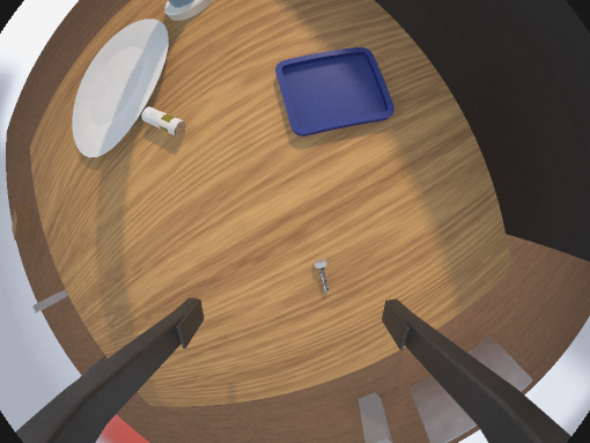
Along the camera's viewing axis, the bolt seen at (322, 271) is 23.5 cm out.
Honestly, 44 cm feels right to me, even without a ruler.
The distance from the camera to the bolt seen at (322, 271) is 23.5 cm.
